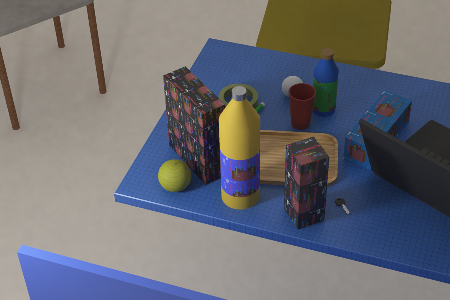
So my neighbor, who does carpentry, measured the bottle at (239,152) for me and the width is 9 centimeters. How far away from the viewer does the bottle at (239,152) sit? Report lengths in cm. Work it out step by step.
Real span ≈ 9.0 cm (as stated)
Edges: (219, 147), (259, 147)
Span in pixels = 259 − 219 = 40 px
Focal length ≈ 880 px
Distance from the camera = focal length × real span ÷ span in pixels = 880 × 9.0 ÷ 40 = 198.0 cm
